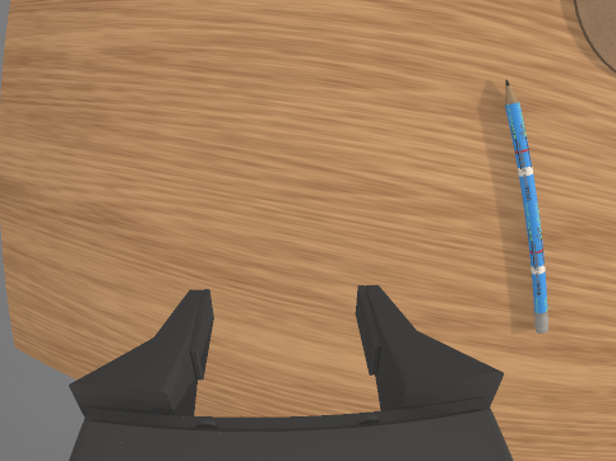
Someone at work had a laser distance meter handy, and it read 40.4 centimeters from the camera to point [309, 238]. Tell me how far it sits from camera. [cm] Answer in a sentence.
The depth is 40.4 centimeters.
